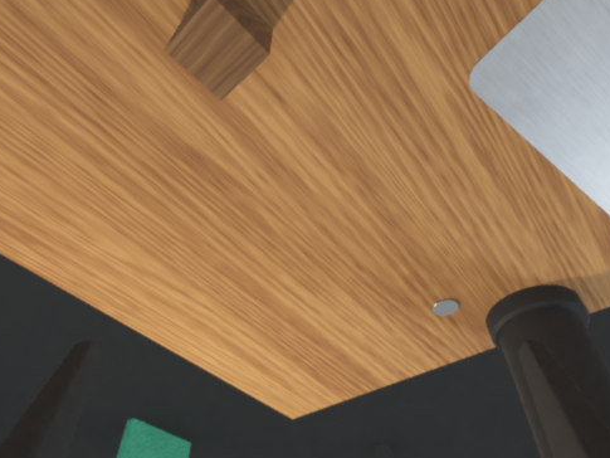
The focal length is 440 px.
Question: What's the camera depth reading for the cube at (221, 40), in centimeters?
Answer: 22.4 cm

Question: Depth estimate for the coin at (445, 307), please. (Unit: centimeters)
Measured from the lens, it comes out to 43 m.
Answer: That 43 m doesn't fit this picture. I'd estimate 43.3 cm.

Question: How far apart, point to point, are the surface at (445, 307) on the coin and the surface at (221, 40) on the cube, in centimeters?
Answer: 32.4 cm

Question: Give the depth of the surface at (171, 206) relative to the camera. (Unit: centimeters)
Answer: 34.7 cm

